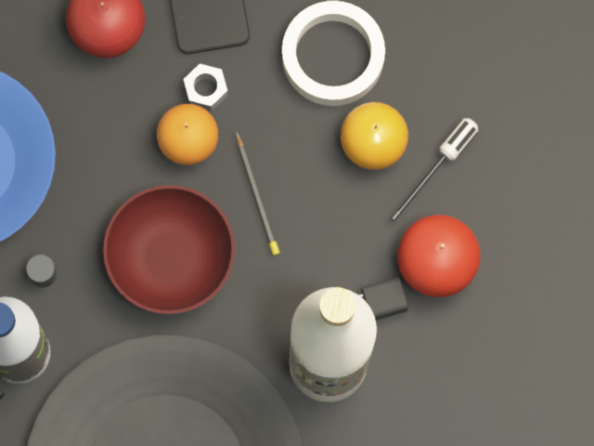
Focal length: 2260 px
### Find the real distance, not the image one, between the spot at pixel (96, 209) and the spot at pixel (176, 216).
Approx. 0.3 ft

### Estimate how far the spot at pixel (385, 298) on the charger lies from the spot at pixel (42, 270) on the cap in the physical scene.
Approx. 1.1 ft

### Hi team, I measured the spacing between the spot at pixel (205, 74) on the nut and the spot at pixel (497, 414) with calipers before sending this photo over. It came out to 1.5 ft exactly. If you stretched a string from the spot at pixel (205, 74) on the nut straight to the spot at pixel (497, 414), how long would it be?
1.5 ft

